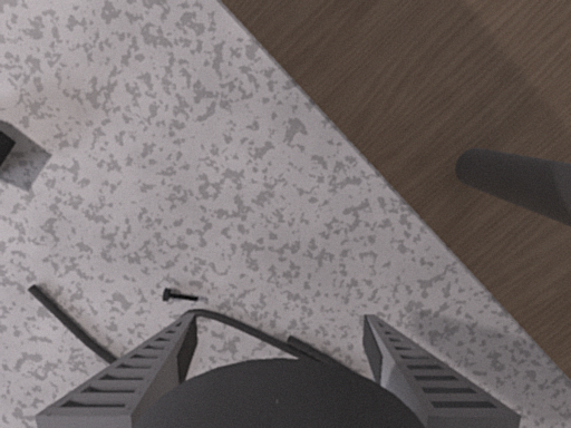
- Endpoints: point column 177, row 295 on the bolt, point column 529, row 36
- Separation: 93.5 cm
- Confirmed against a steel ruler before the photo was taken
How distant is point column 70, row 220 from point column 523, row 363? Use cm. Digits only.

34.4

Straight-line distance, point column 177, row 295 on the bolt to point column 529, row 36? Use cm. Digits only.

93.5

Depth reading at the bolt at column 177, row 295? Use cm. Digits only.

27.8

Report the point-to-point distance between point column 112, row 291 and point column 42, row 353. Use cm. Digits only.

7.8

